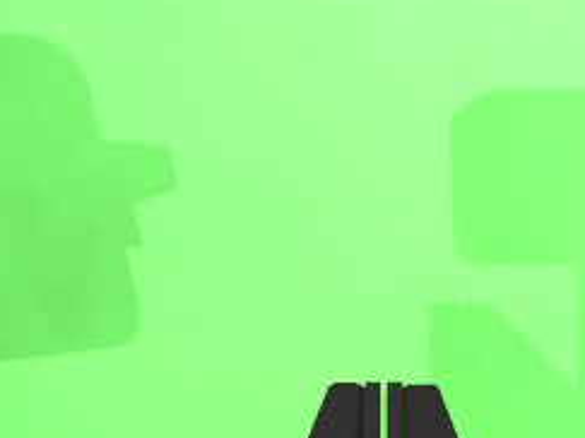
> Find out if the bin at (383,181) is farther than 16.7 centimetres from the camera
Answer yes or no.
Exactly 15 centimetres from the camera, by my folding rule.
no
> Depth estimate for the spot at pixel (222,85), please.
15.2 centimetres
